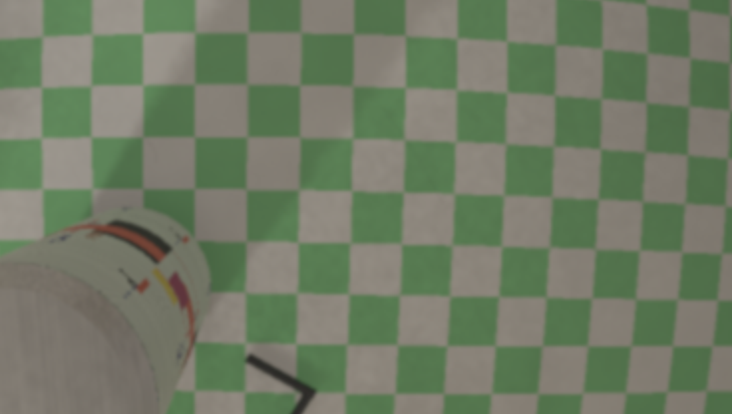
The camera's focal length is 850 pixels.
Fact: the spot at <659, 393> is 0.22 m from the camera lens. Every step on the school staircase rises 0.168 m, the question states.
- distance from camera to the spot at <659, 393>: 0.22 m
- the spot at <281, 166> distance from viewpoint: 0.205 m
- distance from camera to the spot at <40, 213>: 0.199 m
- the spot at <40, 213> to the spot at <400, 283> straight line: 0.092 m
